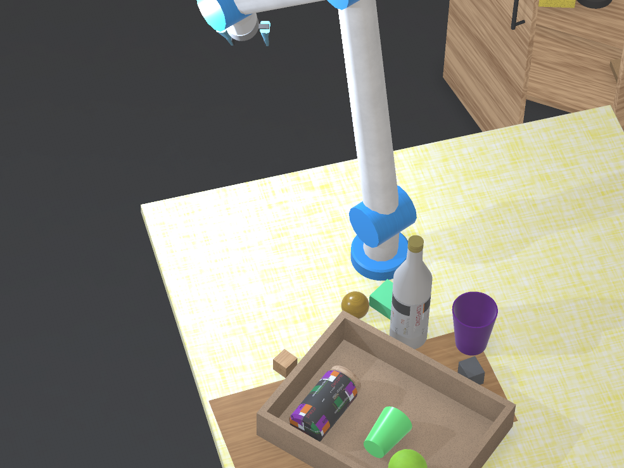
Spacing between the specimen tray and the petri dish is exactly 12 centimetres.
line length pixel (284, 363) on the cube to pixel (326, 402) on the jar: 15 centimetres
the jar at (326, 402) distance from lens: 447 centimetres
